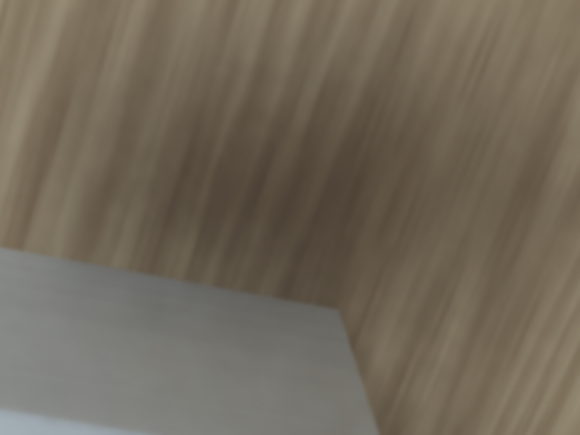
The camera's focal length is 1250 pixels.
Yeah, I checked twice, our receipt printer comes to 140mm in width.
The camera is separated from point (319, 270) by 185mm.
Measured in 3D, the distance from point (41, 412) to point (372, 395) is 67mm.
